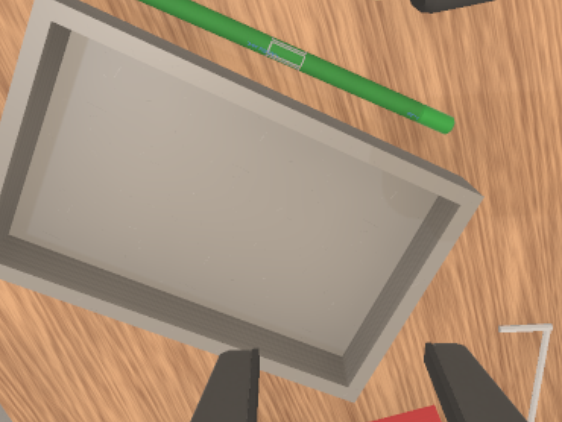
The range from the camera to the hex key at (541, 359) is 236 millimeters.
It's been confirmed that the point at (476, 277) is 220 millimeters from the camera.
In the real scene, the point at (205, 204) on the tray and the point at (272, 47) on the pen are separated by 67 millimeters, point to point.
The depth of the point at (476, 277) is 220 millimeters.
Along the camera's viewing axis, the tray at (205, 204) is 201 millimeters out.
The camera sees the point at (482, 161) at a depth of 199 millimeters.
